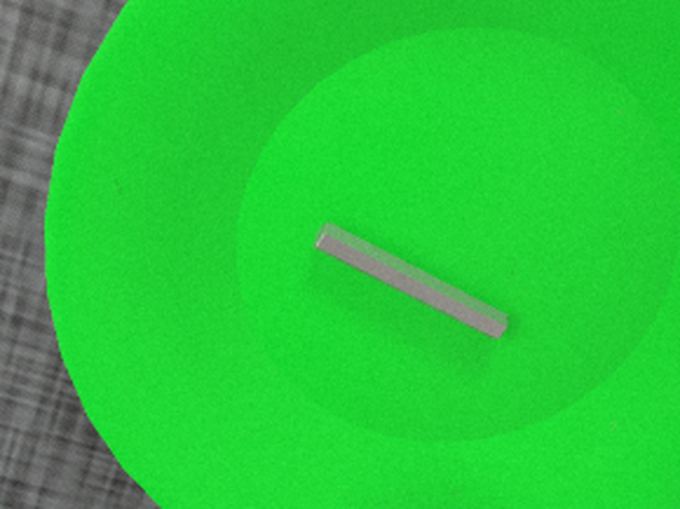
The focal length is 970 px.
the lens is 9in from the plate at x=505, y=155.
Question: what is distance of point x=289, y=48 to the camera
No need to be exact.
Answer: 8in

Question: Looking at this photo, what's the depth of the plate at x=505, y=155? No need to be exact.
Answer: 9in

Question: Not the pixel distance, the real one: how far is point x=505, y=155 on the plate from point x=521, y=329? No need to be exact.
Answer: 2in

